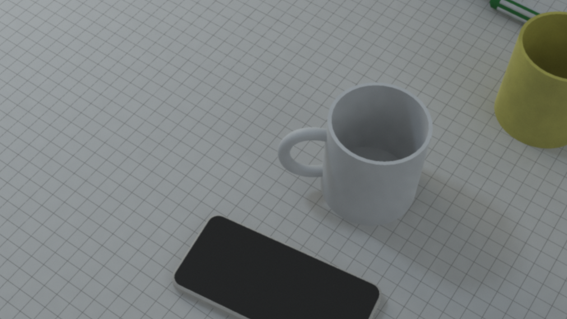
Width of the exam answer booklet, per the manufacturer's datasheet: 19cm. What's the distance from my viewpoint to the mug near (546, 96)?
69.2cm

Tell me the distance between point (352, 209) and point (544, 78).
18.4cm

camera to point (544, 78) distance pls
68cm

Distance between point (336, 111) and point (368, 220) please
9.3cm

